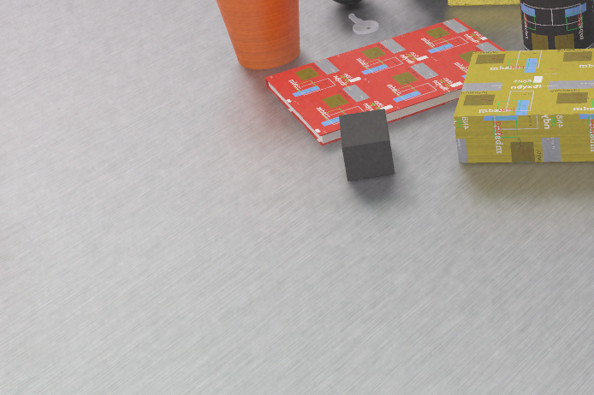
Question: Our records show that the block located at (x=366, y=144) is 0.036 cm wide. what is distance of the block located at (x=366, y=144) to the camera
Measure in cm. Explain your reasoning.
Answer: 0.036 cm can't be right, so I'll go by the picture.
Real size ≈ 3.6 cm
Opposite edges: (342, 148), (389, 141)
Size in pixels = √((389 − 342)² + (148 − 141)²) = 48 px
Focal length ≈ 1210 px
Distance from the camera = focal length × real size ÷ size in pixels = 1210 × 3.6 ÷ 48 = 90.8 cm
